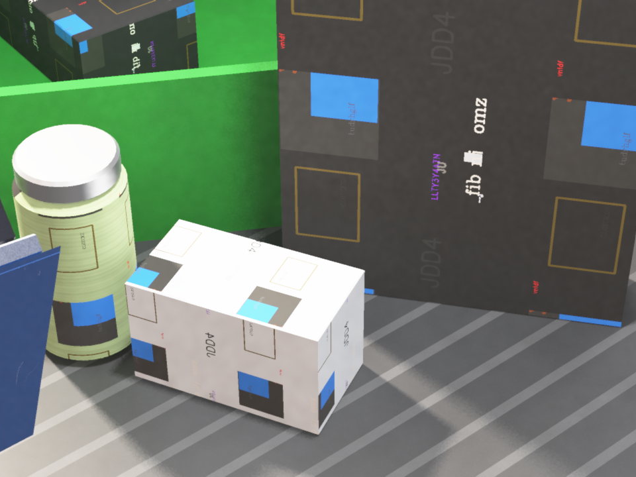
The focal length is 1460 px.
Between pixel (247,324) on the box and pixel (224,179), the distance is 171 mm.
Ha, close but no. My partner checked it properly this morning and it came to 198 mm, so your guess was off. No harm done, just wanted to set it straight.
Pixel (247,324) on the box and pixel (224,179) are 198 mm apart.
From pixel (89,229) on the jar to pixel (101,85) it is 136 mm.
